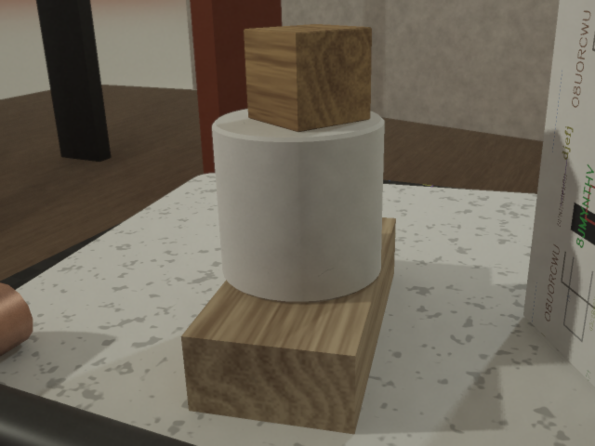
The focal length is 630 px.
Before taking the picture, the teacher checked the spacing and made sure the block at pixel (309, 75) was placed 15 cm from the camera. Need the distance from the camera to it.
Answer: 15 cm
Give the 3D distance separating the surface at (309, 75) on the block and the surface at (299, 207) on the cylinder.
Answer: 3.1 cm
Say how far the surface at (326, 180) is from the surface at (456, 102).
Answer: 267.5 cm
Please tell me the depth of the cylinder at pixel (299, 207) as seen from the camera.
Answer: 15.3 cm
